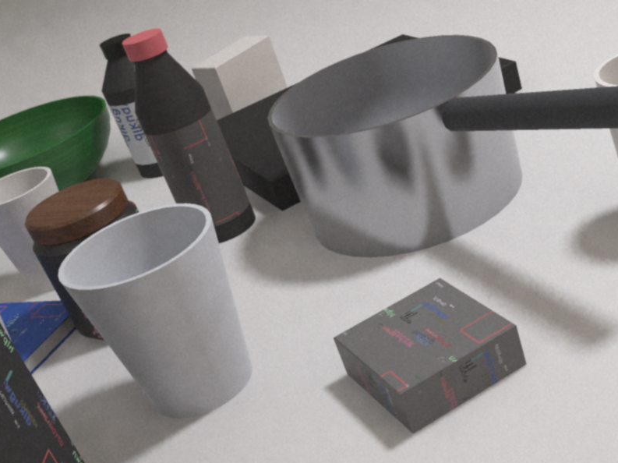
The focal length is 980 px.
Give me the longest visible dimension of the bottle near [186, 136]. 168 mm
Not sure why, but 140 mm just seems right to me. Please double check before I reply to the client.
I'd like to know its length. 168 mm
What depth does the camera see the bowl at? 1047 mm
